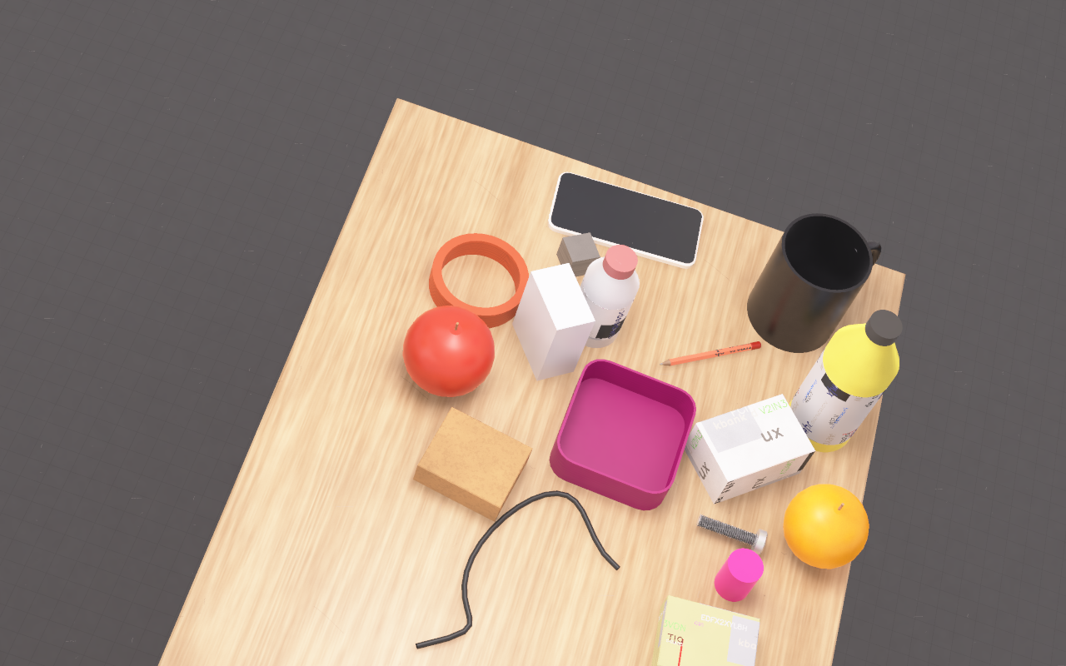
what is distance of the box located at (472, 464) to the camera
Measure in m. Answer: About 1.59m
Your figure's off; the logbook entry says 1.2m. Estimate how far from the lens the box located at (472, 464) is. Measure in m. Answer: 1.2m
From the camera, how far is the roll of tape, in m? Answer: About 1.31m
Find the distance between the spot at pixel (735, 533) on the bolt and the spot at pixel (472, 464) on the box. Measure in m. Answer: About 0.19m
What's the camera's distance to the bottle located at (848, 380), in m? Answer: About 1.21m
